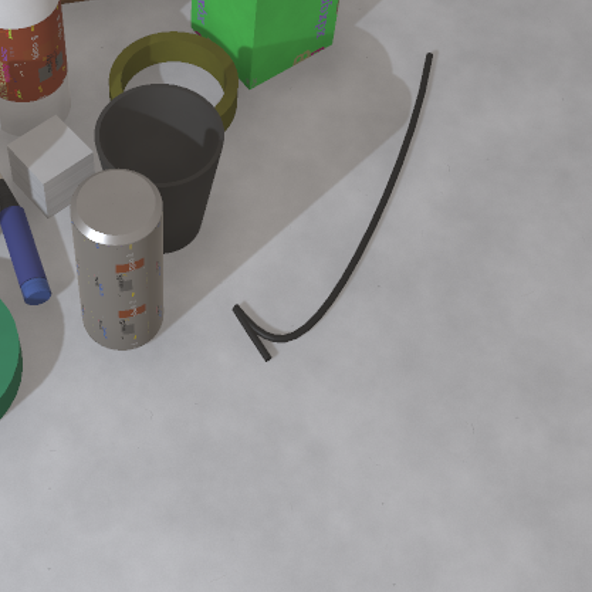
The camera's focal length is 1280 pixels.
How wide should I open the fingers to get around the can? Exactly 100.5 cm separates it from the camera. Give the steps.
Distance = 100.5 cm, as given
Edges: (75, 259), (162, 259)
Size in pixels = 162 - 75 = 87 px
Actual size = distance * size in pixels / focal length = 100.5 * 87 / 1280 = 6.8 cm
